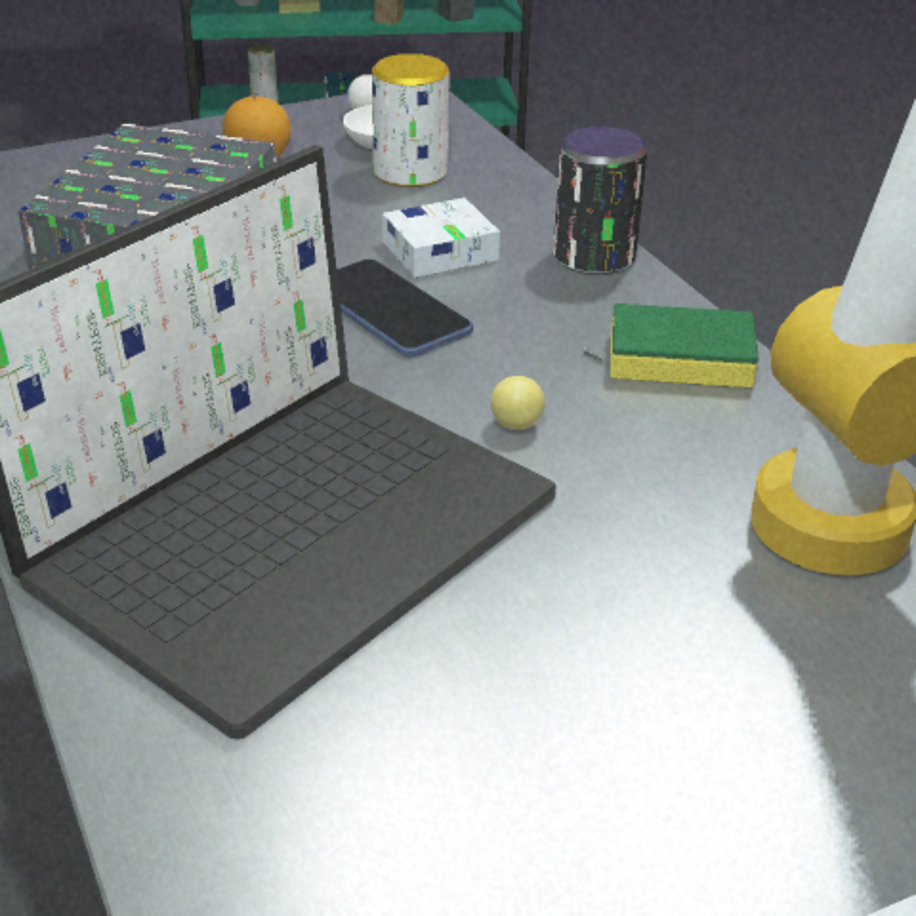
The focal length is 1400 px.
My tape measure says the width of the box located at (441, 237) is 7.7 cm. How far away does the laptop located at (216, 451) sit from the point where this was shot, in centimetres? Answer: 80.2 cm
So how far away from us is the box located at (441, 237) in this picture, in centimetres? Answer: 99.3 cm
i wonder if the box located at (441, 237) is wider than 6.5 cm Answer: yes
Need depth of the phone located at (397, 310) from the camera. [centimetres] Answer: 94.5 cm
